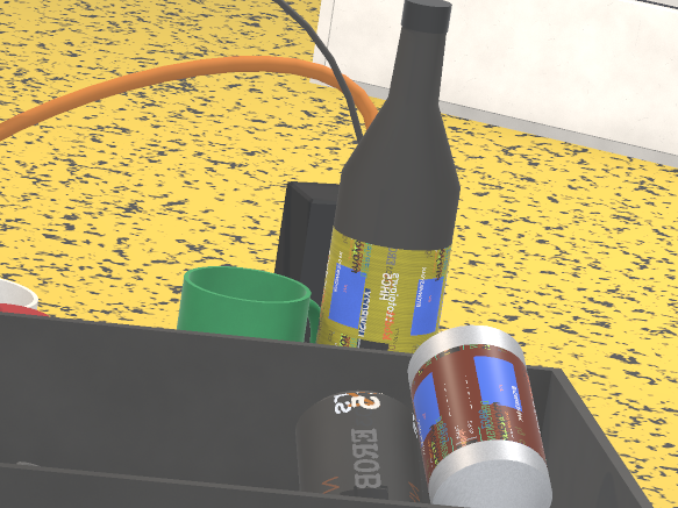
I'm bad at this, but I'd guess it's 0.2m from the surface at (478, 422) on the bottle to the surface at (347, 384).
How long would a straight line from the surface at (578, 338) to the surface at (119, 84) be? Roughly 0.42m.
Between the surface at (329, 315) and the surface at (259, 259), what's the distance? 0.51m or so.
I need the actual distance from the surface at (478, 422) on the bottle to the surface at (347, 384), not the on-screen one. They're about 0.22m apart.
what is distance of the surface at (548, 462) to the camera I'd estimate 2.52m.
